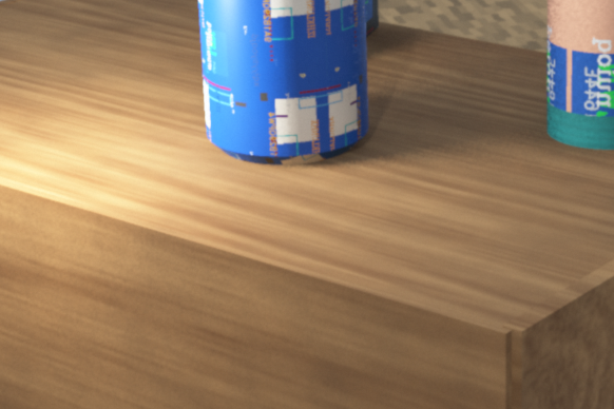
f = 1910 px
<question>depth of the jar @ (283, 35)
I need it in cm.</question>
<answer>Approximately 79 cm</answer>
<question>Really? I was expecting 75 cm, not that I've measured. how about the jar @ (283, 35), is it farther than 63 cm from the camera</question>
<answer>Yes</answer>
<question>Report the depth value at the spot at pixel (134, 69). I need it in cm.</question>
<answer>Approximately 96 cm</answer>
